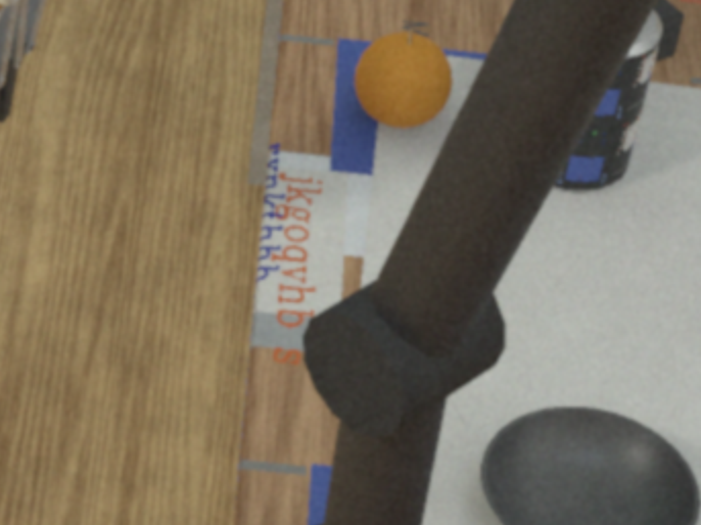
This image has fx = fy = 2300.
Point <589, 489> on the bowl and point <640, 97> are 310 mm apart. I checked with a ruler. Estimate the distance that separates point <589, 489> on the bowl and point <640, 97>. Straight line: 310 mm.
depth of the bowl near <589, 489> 1389 mm from the camera.
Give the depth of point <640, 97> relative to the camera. Depth: 1568 mm.
